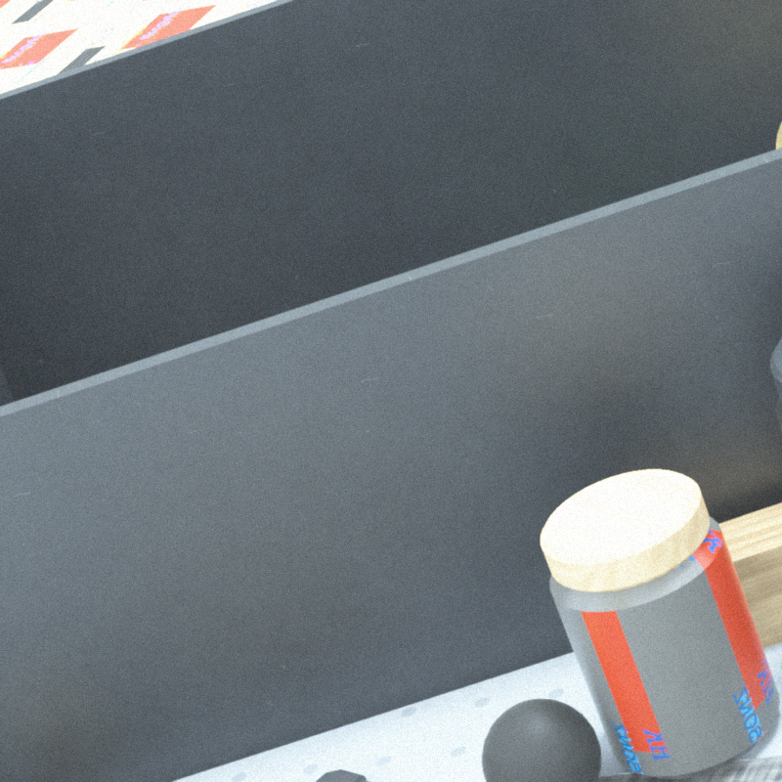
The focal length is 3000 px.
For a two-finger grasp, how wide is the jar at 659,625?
~63 millimetres
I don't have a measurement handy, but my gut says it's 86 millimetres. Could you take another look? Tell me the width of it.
~63 millimetres
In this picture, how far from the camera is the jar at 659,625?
~1033 millimetres
